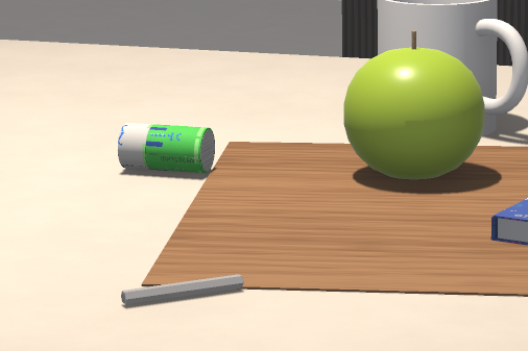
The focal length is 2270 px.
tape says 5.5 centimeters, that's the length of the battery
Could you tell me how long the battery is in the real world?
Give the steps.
Actual span ≈ 5.5 cm (as stated)
So the length is 5.5 cm.
